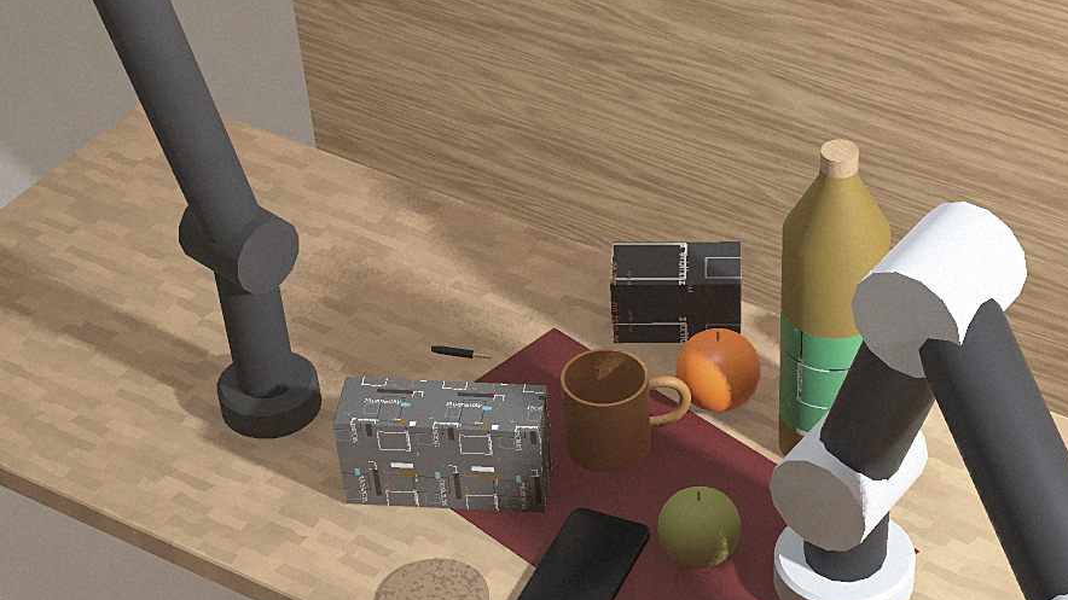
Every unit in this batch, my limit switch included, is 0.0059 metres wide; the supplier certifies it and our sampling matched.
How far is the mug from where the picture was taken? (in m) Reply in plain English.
1.89 metres, roughly.
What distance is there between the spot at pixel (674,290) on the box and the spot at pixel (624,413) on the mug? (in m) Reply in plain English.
It's about 0.18 metres.
